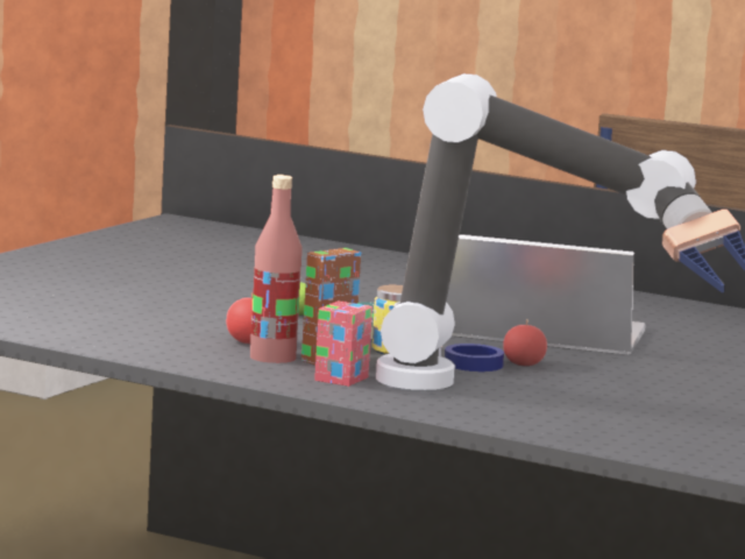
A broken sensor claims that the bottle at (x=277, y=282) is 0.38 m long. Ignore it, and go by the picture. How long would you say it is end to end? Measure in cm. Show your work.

Depth ~ 448.2 cm
Edges: (272, 362), (282, 176)
Span in the image = sqrt((282 - 272)**2 + (362 - 176)**2) = 186 px
Focal length ~ 2760 px
Physical span = depth * span in the image / focal length = 448.2 * 186 / 2760 = 30.2 cm
